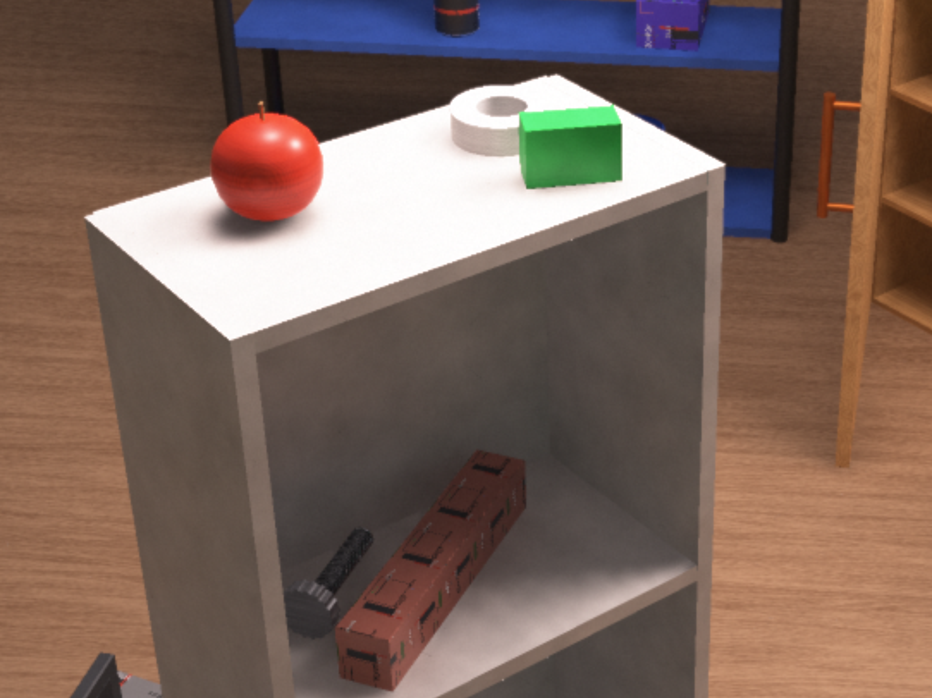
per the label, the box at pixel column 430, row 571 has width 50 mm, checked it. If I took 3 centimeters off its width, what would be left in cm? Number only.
2
